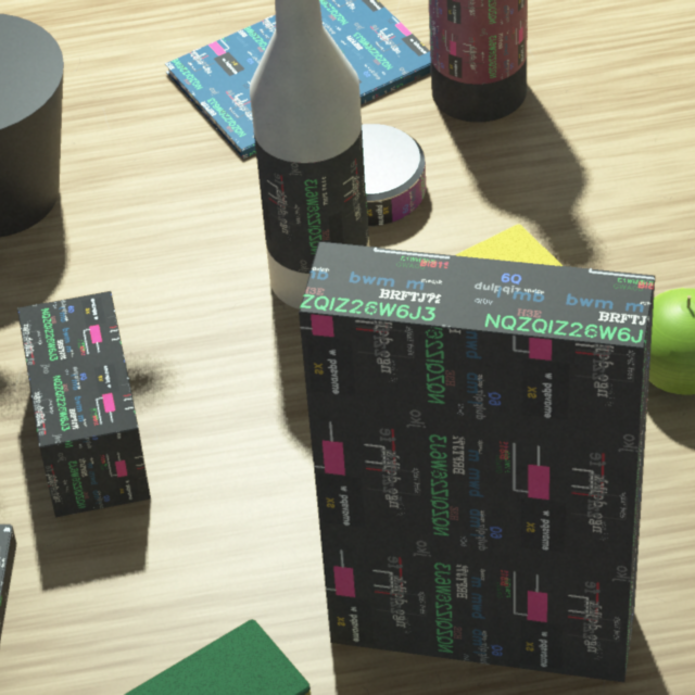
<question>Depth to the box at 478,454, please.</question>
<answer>139cm.</answer>
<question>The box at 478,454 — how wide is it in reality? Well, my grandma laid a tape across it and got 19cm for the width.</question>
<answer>19cm.</answer>
